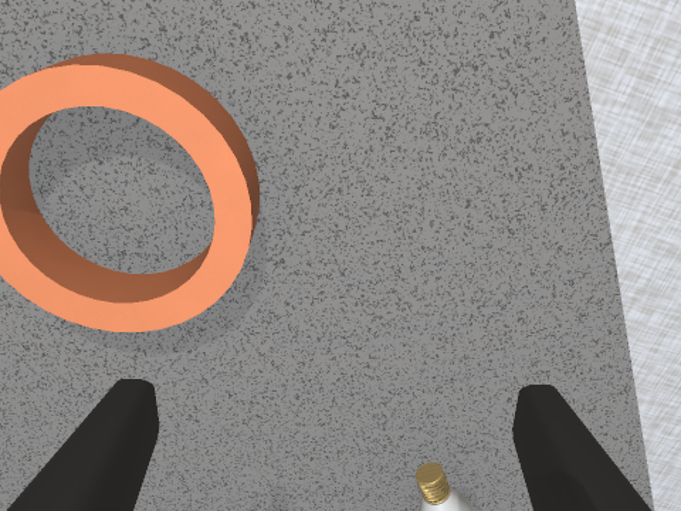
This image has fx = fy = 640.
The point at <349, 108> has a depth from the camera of 9 in.
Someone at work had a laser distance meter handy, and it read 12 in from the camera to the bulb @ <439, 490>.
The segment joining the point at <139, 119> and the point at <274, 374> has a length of 5 in.
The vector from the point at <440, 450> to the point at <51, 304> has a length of 8 in.
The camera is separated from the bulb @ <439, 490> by 12 in.
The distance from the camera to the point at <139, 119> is 10 in.
